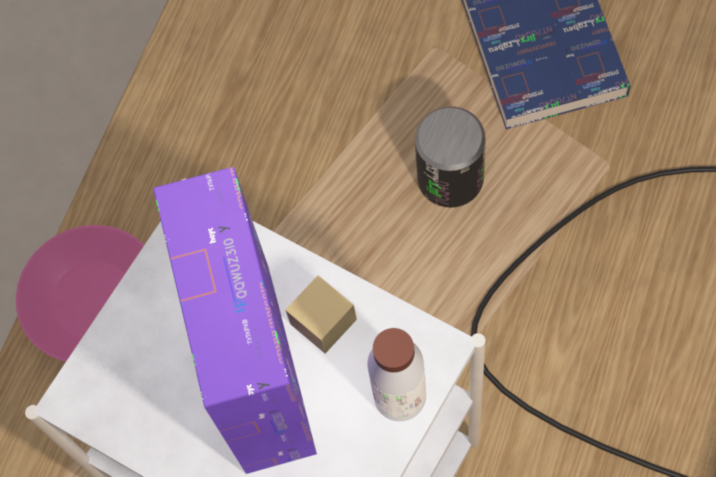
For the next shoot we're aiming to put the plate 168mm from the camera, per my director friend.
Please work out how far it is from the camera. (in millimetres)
1608mm.
